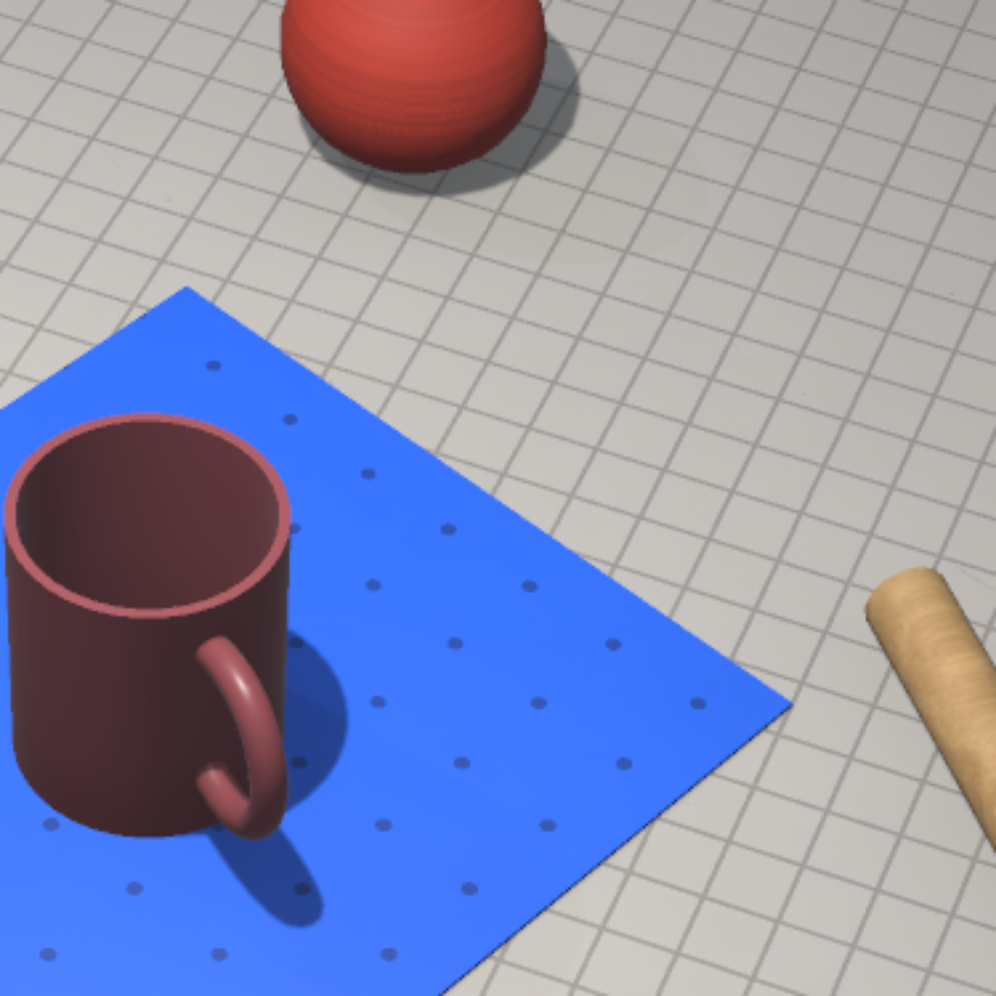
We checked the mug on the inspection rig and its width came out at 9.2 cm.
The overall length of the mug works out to 14.4 cm.
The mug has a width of 9.2 cm.
